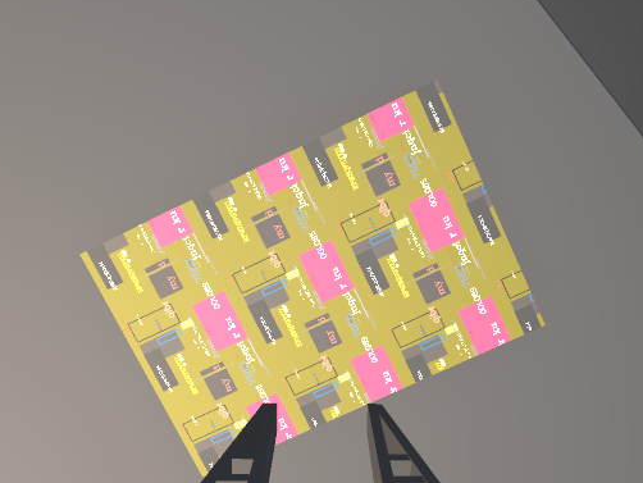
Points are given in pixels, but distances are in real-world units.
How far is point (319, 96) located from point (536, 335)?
21.7 cm
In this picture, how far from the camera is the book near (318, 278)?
35.7 cm
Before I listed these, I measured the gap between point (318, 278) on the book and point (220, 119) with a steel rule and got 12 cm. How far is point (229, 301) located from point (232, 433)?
8.8 cm
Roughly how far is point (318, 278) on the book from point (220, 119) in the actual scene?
12 cm
